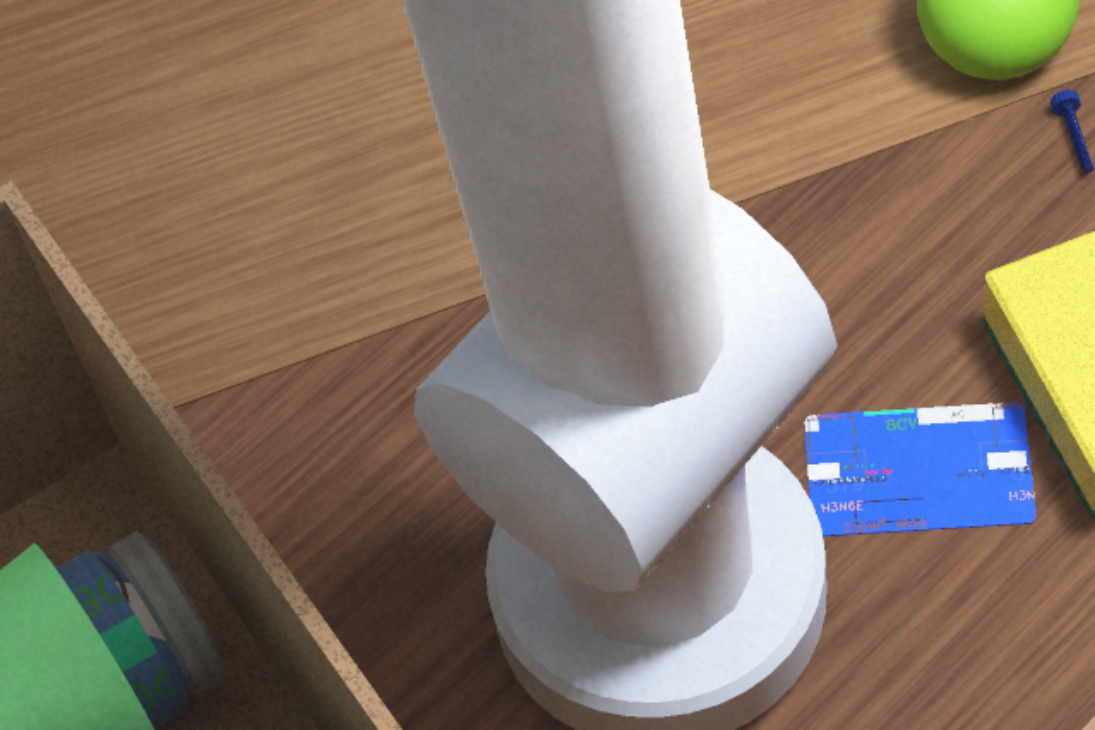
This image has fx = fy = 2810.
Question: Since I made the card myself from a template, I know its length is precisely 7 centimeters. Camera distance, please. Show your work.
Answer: Actual size ≈ 7.0 cm (from the question)
Edge pixels: (810, 476), (1029, 462)
Apparent size = √((1029 − 810)² + (476 − 462)²) = 219 px
Depth = focal length × actual size ÷ apparent size = 2810 × 7.0 ÷ 219 = 89.8 cm
